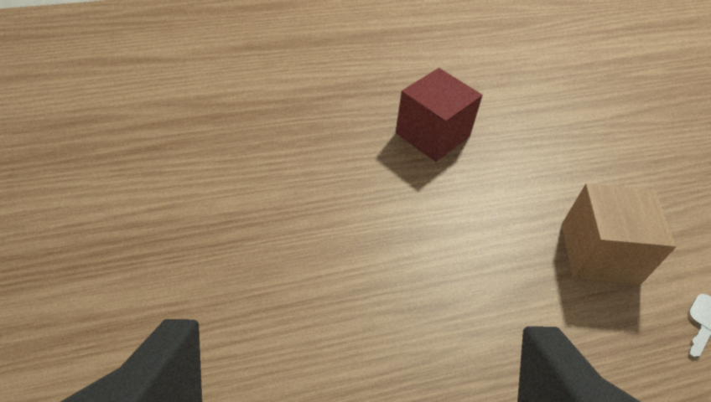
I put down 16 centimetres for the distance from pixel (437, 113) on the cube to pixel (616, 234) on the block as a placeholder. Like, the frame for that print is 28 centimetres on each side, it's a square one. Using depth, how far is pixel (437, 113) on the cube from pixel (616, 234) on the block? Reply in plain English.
A straight line from pixel (437, 113) on the cube to pixel (616, 234) on the block would be 14.4 centimetres long.
